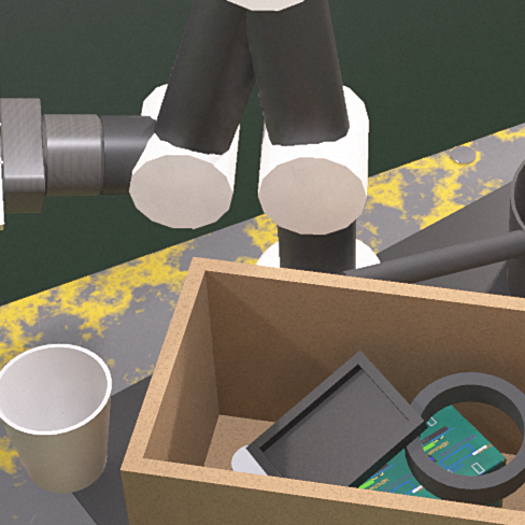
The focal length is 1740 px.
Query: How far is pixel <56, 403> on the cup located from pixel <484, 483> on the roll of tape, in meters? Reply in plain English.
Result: ~0.36 m
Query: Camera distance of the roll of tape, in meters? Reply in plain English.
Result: Depth: 1.22 m.
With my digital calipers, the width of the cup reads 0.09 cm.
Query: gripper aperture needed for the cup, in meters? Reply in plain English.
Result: About 0.09 m, going by the photo. Is 0.09 cm a typo?
